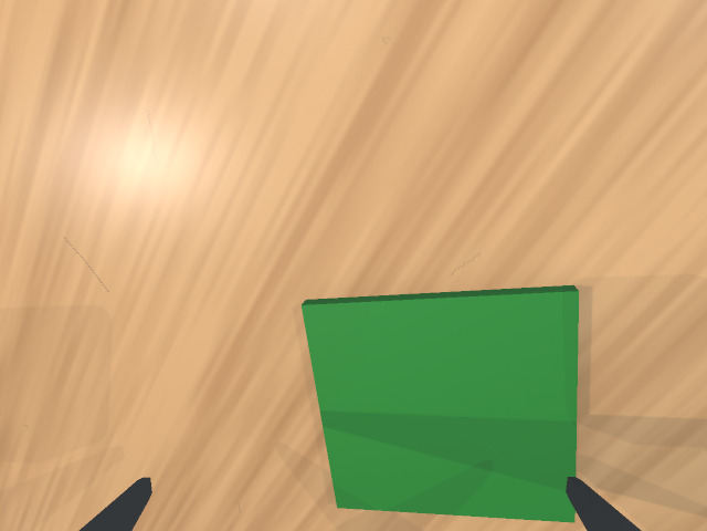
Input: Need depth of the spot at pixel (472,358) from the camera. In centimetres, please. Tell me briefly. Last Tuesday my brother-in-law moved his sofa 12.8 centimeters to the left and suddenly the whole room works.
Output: The depth at the spot at pixel (472,358) is 11.2 centimetres.
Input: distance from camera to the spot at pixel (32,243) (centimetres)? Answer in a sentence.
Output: The spot at pixel (32,243) has a depth from the camera of 13.5 centimetres.
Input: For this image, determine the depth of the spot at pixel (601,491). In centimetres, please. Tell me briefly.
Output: The depth of the spot at pixel (601,491) is 12.1 centimetres.
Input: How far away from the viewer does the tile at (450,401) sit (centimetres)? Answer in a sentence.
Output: The z-distance from the camera to the tile at (450,401) is 11.7 centimetres.
